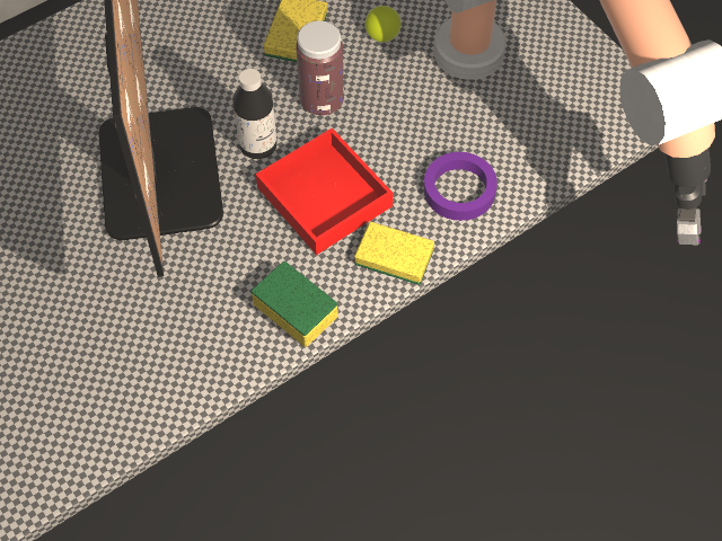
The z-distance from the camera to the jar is 1.8 m.
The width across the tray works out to 0.15 m.
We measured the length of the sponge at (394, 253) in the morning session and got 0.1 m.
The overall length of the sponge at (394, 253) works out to 0.1 m.
